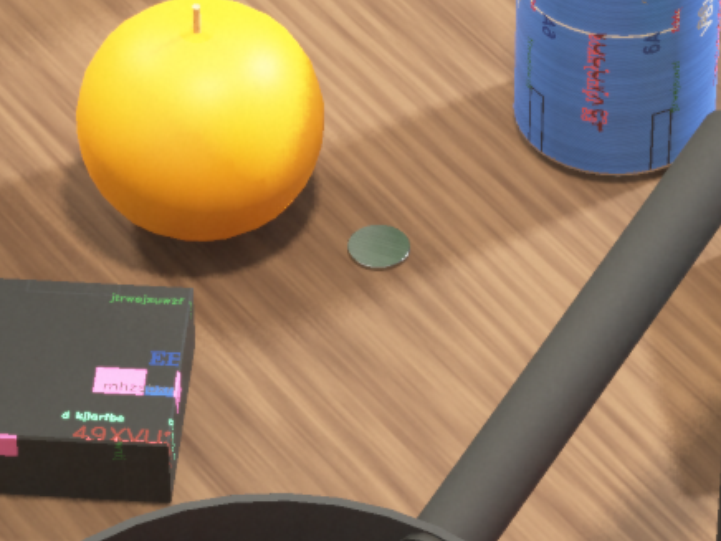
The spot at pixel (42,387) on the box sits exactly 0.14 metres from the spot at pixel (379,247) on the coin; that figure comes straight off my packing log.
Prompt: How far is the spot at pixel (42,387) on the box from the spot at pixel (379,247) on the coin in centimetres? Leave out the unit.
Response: 14

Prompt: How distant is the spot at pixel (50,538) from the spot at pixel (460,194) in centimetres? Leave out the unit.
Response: 20

